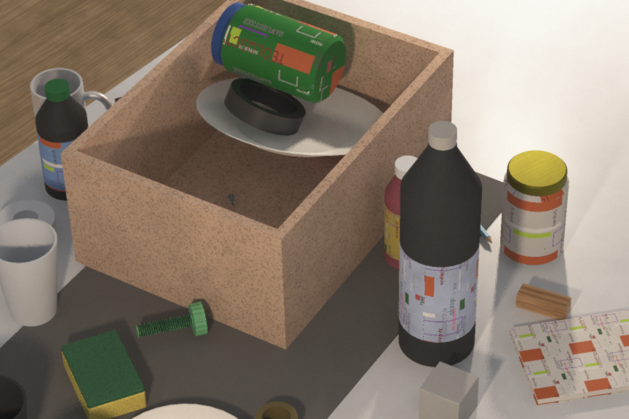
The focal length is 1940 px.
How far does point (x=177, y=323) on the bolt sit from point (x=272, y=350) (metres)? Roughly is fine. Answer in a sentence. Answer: The straight-line distance between point (x=177, y=323) on the bolt and point (x=272, y=350) is 0.1 m.
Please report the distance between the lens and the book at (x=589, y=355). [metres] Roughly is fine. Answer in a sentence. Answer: The distance from the camera to the book at (x=589, y=355) is 2.2 m.
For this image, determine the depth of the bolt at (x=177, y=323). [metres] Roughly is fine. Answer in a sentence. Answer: The distance from the camera to the bolt at (x=177, y=323) is 2.2 m.
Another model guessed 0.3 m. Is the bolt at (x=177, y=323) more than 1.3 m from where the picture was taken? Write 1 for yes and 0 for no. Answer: 1
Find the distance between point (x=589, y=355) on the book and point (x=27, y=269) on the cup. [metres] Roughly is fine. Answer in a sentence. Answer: A straight line from point (x=589, y=355) on the book to point (x=27, y=269) on the cup would be 0.6 m long.
